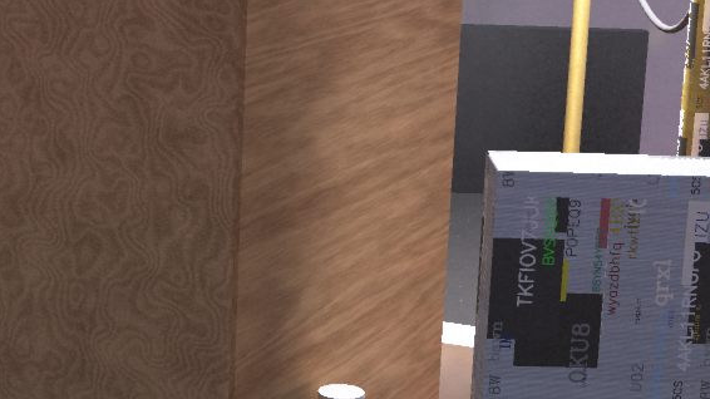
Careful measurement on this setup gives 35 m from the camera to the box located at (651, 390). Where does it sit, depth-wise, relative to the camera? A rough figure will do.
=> 35 m can't be right. It looks like about 1.4 m.
